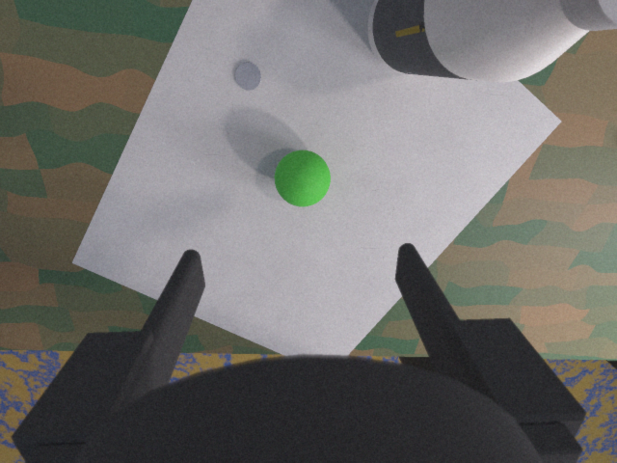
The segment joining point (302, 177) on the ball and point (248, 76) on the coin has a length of 8.3 cm.
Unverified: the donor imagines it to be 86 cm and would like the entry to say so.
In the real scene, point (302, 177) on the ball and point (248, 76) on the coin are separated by 8.3 cm, point to point.
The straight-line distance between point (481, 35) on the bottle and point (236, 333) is 31.7 cm.
